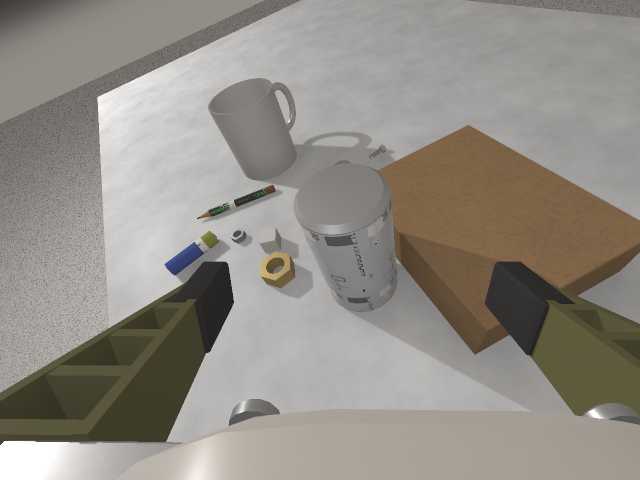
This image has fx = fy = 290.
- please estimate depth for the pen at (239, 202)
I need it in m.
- 0.398 m
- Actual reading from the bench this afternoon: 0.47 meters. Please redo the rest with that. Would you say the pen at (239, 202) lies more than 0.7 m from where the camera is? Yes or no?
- no
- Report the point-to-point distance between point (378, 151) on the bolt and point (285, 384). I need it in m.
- 0.357 m
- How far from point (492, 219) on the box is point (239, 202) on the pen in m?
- 0.353 m
